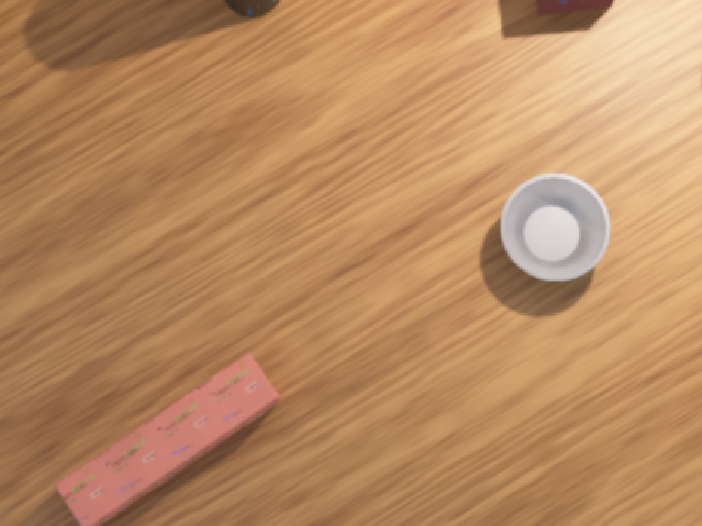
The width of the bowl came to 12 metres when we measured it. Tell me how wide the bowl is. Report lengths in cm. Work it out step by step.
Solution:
12 metres can't be right, so I'll go by the picture.
Depth ≈ 200.3 cm
Opposite edges: (501, 227), (609, 227)
Size in pixels = 609 - 501 = 108 px
Focal length ≈ 2430 px
True size = depth × size in pixels / focal length = 200.3 × 108 / 2430 = 8.9 cm
